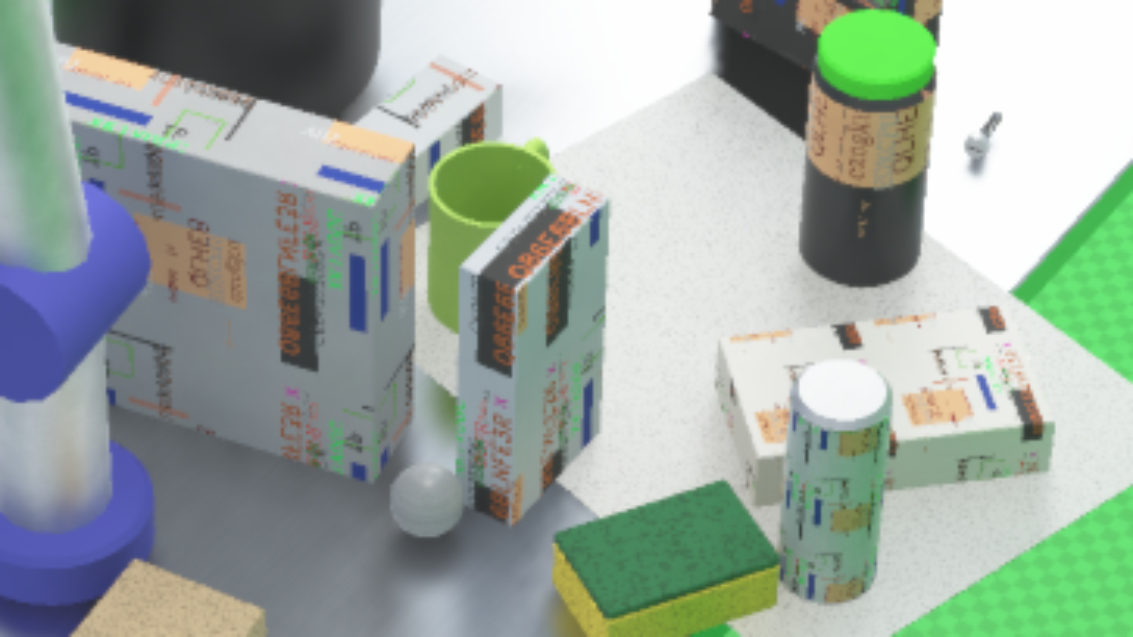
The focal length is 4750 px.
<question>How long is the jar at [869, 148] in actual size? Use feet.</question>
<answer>0.5 ft</answer>
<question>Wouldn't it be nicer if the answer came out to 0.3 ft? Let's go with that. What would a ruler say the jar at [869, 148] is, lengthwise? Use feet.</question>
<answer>0.5 ft</answer>
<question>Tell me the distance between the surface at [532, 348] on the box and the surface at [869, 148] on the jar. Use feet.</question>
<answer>0.8 ft</answer>
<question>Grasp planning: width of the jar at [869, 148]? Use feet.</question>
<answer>0.2 ft</answer>
